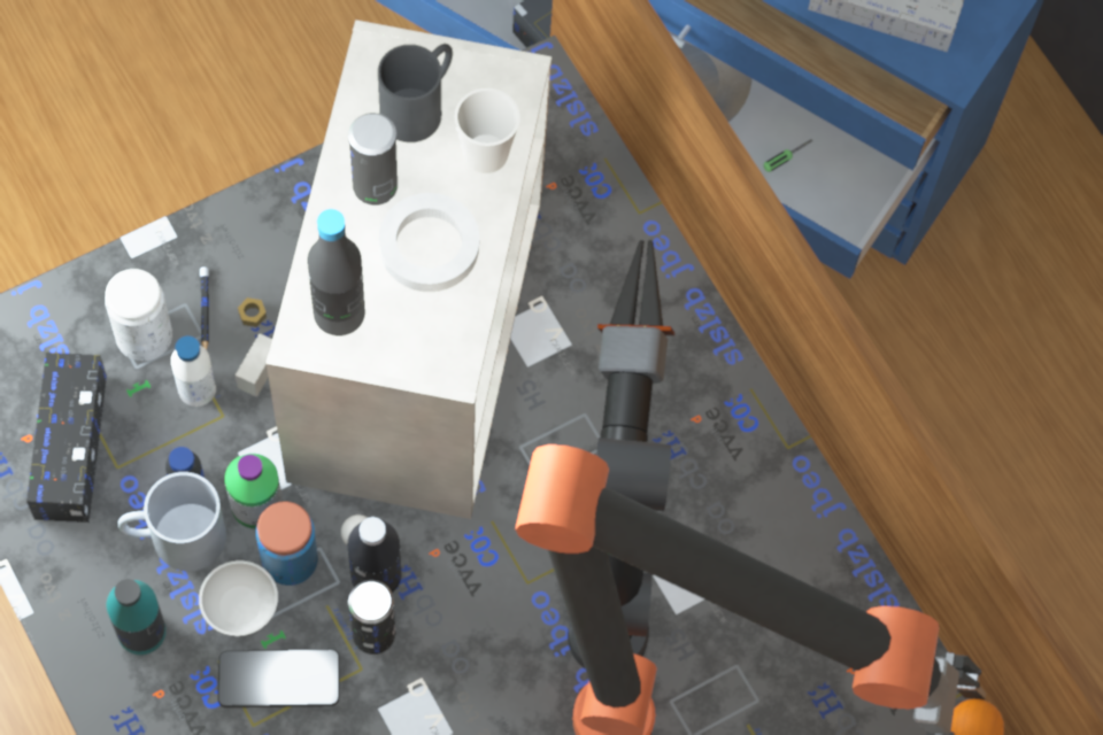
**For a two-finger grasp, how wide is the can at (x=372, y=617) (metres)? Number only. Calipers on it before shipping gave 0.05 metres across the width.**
0.05

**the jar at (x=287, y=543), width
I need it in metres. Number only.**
0.07

